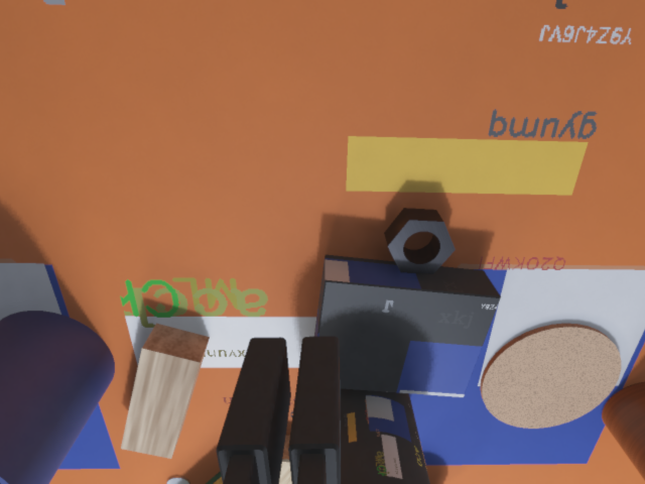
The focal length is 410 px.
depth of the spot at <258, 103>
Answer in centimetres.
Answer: 20.2 cm.
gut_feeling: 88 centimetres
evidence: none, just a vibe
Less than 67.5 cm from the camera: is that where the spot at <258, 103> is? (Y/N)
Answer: Y.
